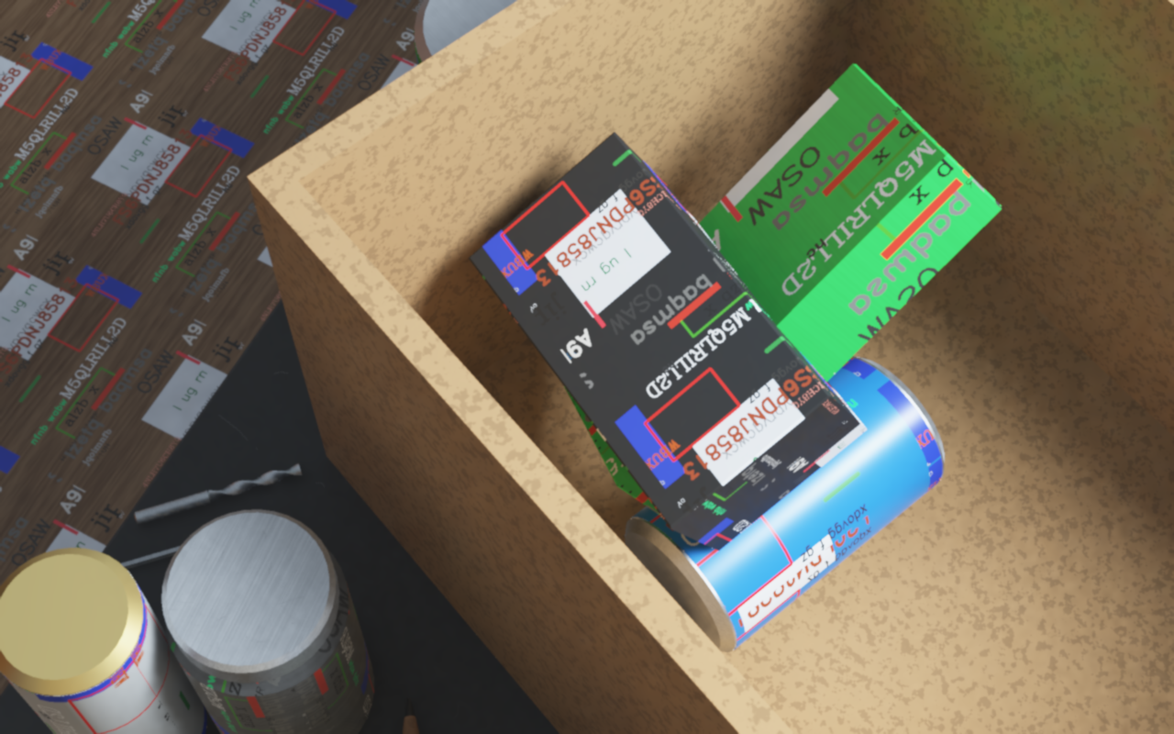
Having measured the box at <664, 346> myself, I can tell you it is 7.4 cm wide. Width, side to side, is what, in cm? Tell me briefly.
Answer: 7.4 cm, going by the figure you gave.
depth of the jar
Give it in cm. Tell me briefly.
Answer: The depth is 65.1 cm.
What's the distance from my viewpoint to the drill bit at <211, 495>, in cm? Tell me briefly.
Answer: Depth: 80.1 cm.
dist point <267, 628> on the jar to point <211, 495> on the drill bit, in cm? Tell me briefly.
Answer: It comes to 16.2 cm.
